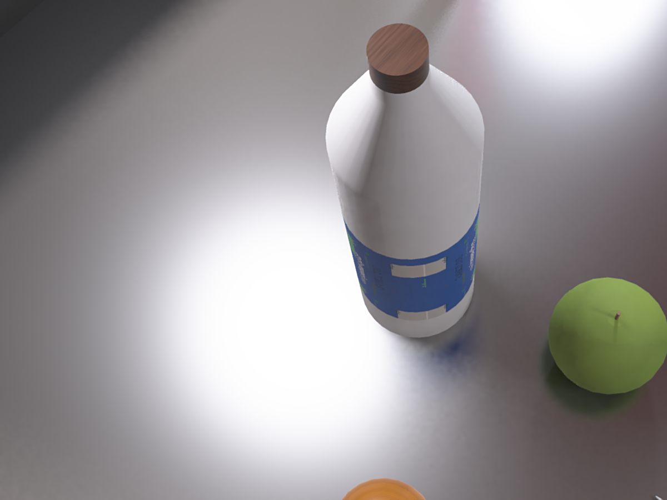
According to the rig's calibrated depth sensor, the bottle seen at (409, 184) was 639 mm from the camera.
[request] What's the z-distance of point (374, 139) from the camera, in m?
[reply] Around 0.624 m.
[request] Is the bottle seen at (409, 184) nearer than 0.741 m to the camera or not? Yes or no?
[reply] Yes.
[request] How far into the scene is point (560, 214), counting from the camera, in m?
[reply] Around 0.96 m.
